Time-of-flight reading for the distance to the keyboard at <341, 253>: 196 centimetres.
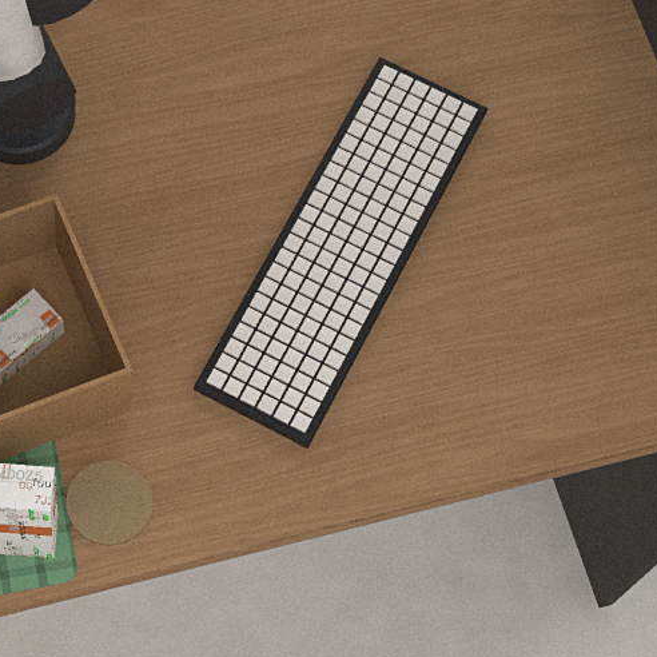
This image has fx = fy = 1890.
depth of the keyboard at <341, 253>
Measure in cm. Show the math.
Depth ≈ 196.0 cm (given)
There's nothing to calculate: the depth is 196.0 cm.
